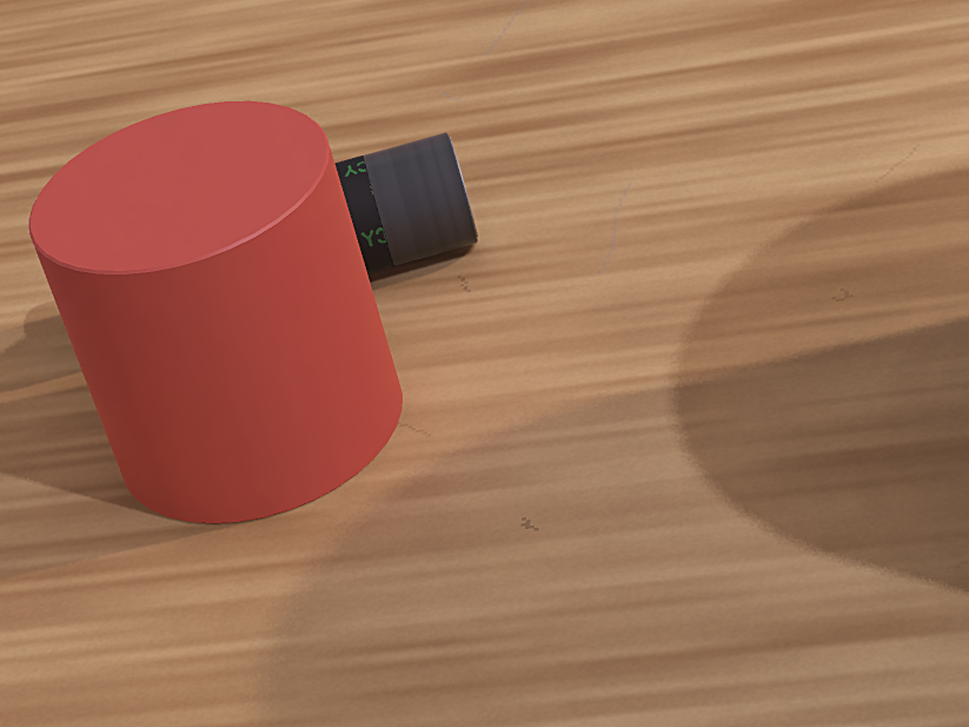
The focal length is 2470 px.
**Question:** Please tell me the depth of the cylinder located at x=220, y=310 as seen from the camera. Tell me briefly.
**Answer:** About 33 centimeters.

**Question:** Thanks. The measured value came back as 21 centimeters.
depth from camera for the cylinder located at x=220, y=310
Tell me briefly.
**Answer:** Based on your figure, 21 centimeters.

